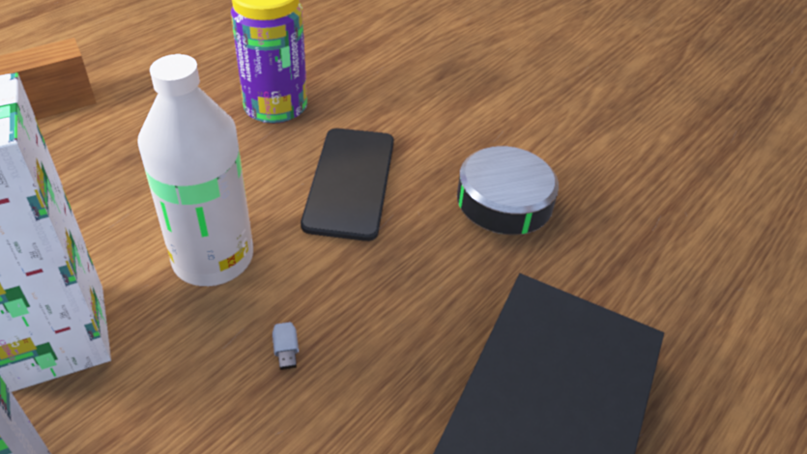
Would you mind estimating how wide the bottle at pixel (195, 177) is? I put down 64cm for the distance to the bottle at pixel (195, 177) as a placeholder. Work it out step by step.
Distance from the camera ≈ 46.6 cm
Endpoints: (148, 181), (239, 158)
Apparent size = sqrt((239 - 148)^2 + (181 - 158)^2) = 94 px
Focal length ≈ 650 px
Real size = distance from the camera * apparent size / focal length = 46.6 * 94 / 650 = 6.7 cm
